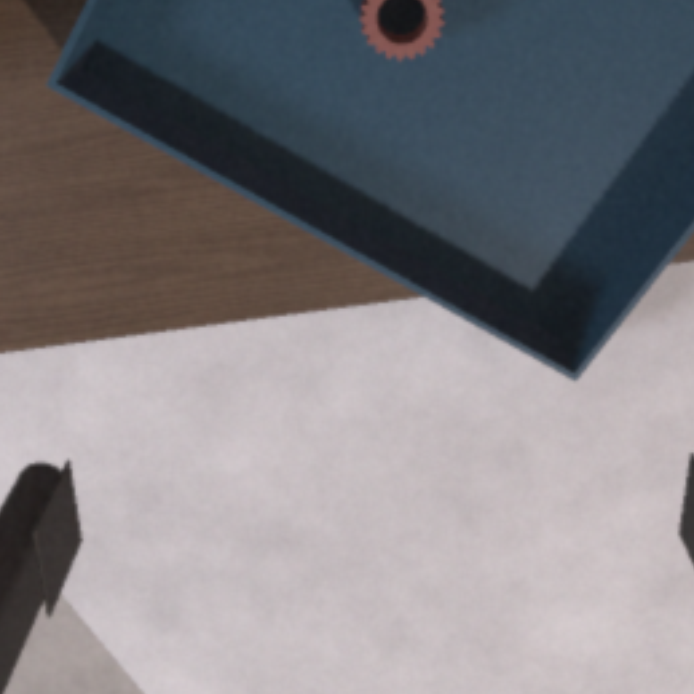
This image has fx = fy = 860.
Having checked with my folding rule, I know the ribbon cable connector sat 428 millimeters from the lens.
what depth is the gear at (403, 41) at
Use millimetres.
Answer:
Approximately 276 millimeters.
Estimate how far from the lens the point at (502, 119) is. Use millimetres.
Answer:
Approximately 302 millimeters.
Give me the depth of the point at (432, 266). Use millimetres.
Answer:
Approximately 331 millimeters.
